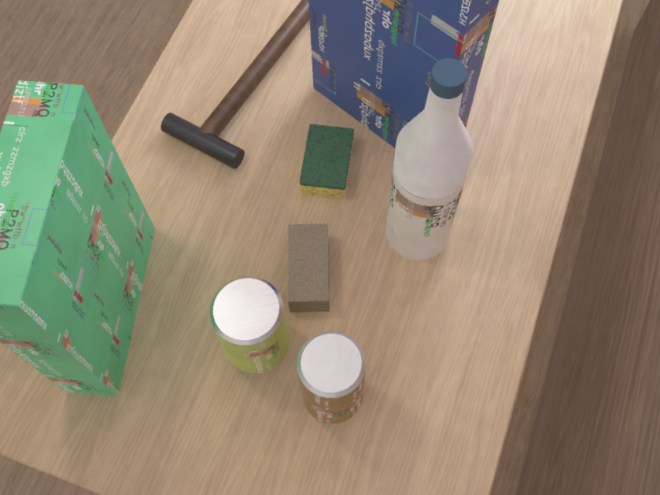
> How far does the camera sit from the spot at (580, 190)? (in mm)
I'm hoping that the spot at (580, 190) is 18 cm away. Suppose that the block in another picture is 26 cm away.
roughly 1896 mm
